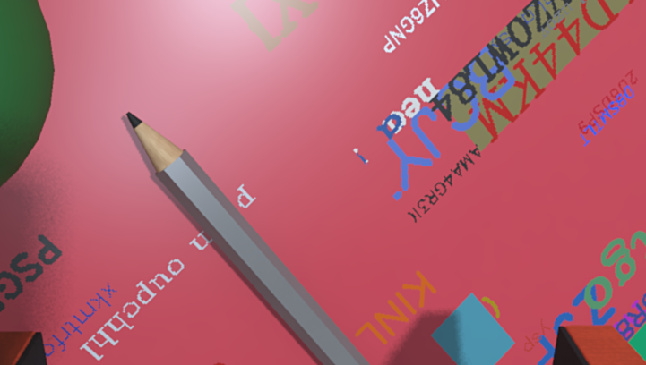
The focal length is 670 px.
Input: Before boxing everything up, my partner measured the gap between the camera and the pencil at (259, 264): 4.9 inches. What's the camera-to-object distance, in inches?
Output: 4.9 inches
